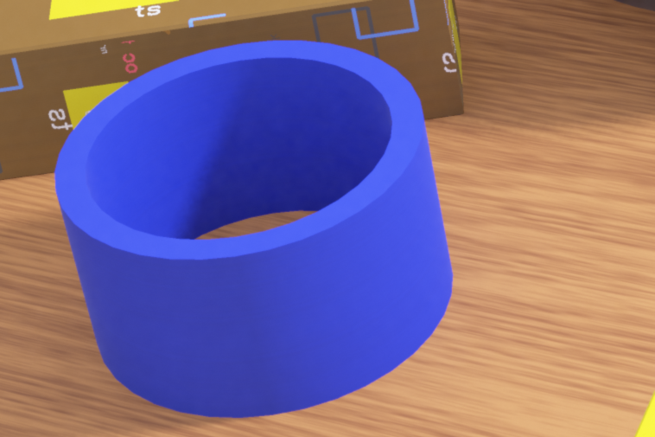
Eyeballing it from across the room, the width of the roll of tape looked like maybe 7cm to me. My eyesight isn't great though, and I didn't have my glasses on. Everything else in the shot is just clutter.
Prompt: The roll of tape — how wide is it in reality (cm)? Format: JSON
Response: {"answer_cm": 8.9}

